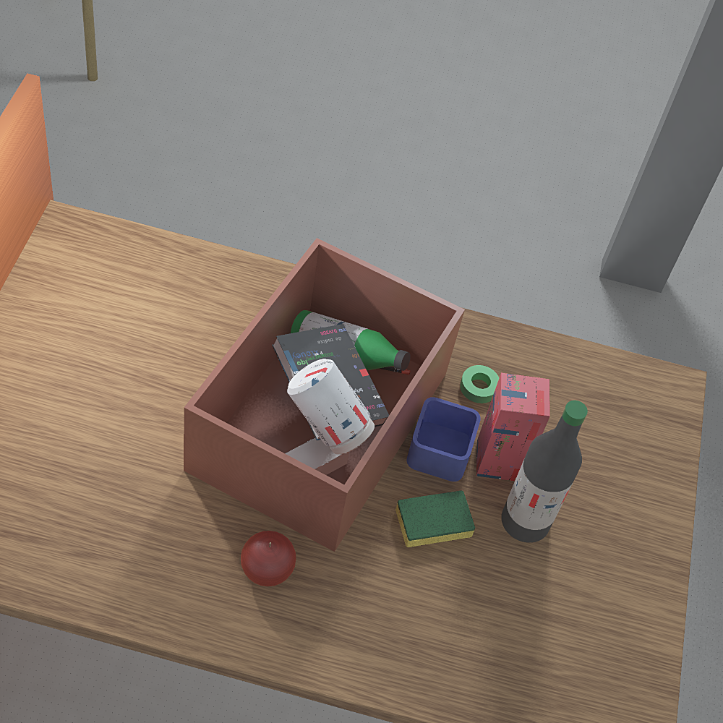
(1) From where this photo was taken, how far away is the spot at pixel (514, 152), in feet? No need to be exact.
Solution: ~11 ft
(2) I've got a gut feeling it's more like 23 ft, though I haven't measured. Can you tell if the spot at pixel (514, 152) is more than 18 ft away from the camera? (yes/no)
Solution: no
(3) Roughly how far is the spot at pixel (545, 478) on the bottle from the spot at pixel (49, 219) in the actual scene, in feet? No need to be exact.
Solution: ~3 ft
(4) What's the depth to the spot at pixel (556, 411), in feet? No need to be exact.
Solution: ~7 ft
